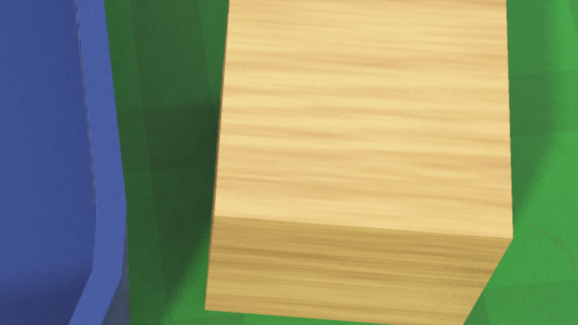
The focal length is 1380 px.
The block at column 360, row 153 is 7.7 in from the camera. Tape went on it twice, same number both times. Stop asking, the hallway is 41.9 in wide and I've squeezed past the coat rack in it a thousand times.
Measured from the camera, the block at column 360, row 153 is 7.7 in away.
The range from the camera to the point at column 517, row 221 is 9.2 in.
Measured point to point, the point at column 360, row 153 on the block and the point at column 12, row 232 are 2.4 in apart.
